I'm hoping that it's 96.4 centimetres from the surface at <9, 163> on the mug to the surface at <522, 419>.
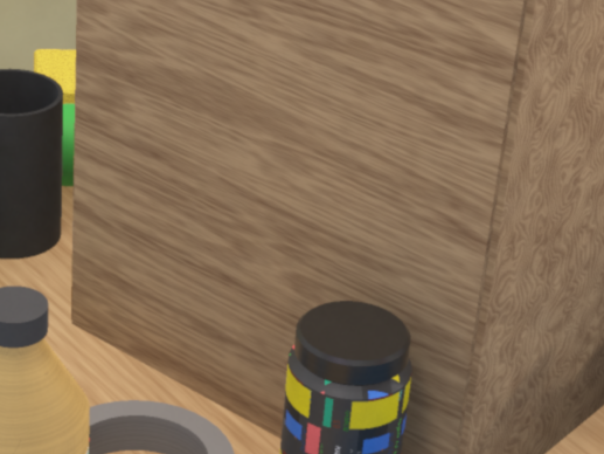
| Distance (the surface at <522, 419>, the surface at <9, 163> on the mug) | 36.5 centimetres |
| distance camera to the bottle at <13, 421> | 80.8 centimetres |
